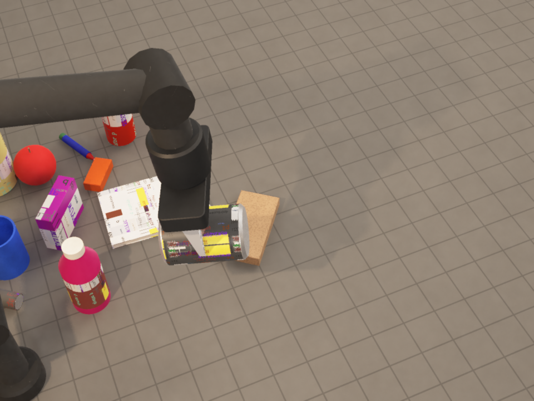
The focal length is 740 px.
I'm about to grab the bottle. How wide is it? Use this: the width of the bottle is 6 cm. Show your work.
Physical size = 6.0 cm (as stated)
No estimate is needed, so the answer is 6.0 cm.
